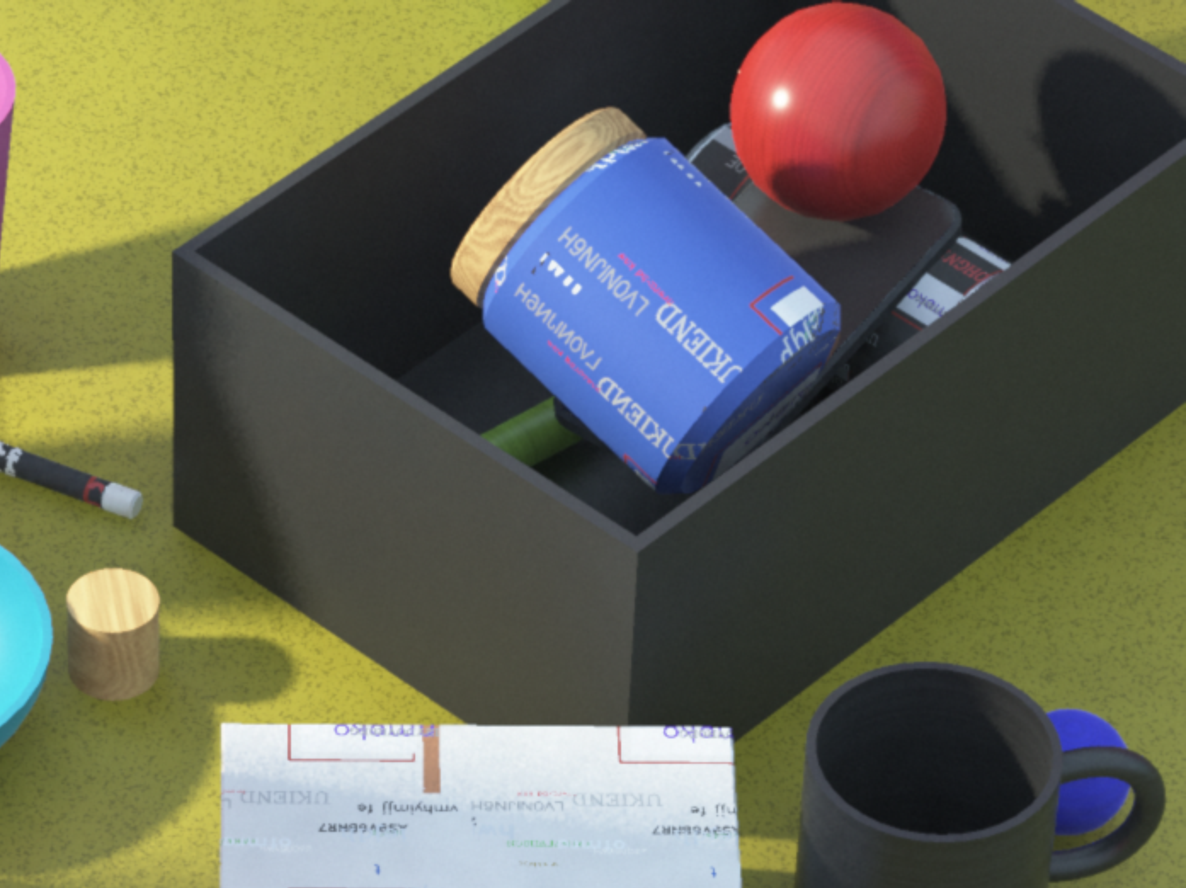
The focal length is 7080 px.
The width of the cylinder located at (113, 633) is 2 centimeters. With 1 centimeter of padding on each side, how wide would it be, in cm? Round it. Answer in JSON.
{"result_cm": 4}
